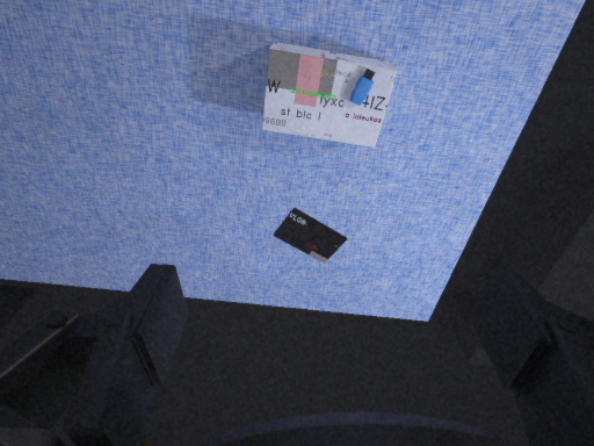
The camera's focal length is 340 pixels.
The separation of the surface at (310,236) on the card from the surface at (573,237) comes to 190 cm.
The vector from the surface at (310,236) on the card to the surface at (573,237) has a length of 190 cm.
